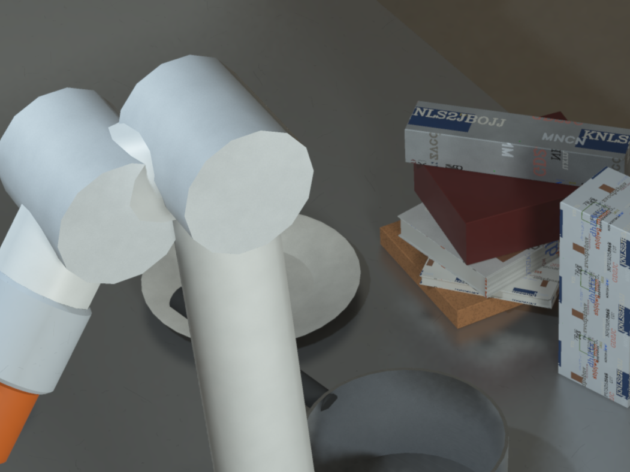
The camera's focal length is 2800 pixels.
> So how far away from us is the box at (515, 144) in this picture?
The depth is 250 centimeters.
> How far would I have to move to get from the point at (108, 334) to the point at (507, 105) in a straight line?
I get 195 centimeters.
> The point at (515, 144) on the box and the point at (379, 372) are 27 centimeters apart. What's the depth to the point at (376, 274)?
That's 243 centimeters.
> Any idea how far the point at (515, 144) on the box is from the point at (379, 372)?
27 centimeters, going by the figure you gave.
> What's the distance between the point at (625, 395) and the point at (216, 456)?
Straight line: 62 centimeters.
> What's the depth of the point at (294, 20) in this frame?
Depth: 275 centimeters.
